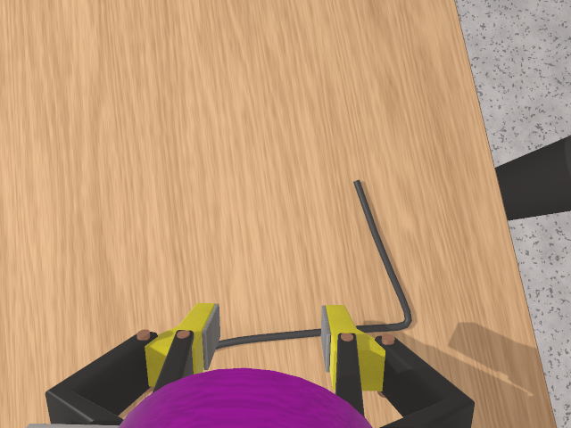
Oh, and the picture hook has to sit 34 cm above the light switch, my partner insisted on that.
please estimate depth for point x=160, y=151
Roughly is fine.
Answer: 24 cm
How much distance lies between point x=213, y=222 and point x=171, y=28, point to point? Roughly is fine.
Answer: 15 cm
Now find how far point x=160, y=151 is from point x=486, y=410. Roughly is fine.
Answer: 28 cm
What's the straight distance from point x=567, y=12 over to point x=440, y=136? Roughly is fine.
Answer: 115 cm
